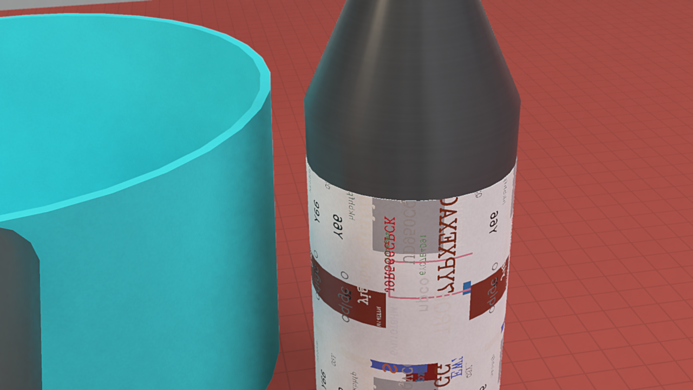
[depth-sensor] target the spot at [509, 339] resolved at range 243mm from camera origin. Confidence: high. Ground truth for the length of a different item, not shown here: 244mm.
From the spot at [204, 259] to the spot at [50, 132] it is 121mm.
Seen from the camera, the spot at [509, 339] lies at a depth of 243mm.
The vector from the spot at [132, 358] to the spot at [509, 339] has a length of 110mm.
